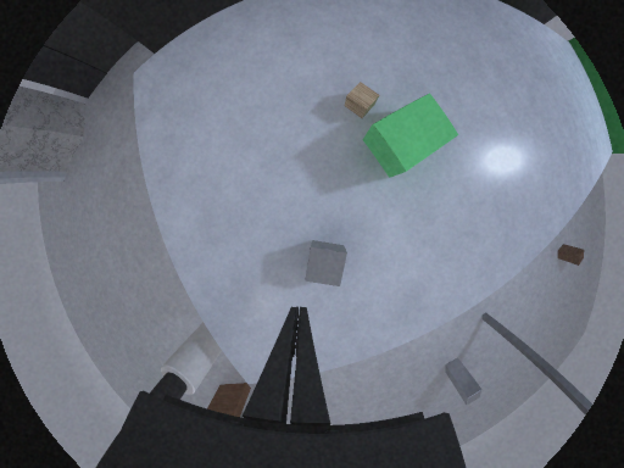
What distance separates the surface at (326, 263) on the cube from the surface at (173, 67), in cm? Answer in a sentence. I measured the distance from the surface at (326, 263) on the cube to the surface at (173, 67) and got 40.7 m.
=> I think there's been a mix-up: it looks like 40.7 centimeters, not 40.7 m.
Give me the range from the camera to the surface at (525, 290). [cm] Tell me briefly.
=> 94.2 centimeters.
